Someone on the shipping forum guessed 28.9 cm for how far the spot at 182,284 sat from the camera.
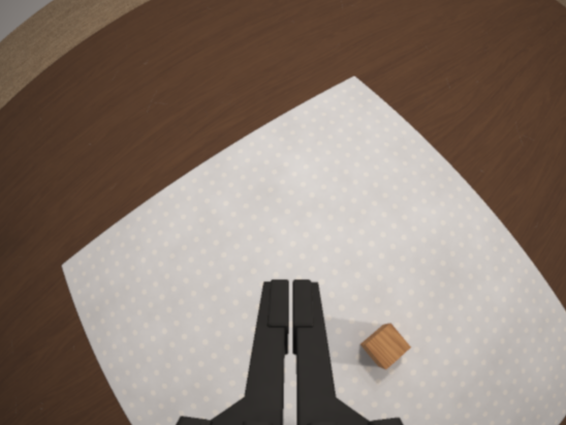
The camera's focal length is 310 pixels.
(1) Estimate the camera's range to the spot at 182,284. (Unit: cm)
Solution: roughly 25 cm
